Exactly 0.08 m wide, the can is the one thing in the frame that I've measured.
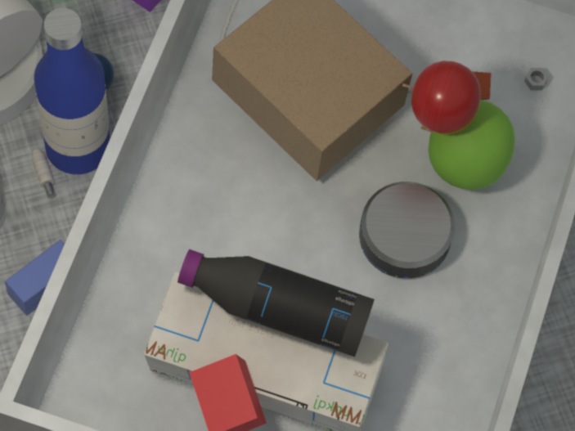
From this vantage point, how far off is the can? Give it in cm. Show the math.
Real span ≈ 8.0 cm (given)
Edge pixels: (361, 219), (450, 241)
Span in pixels = sqrt((450 - 361)^2 + (241 - 219)^2) = 92 px
Focal length ≈ 1920 px
Depth = focal length * real span / span in pixels = 1920 * 8.0 / 92 = 167.0 cm
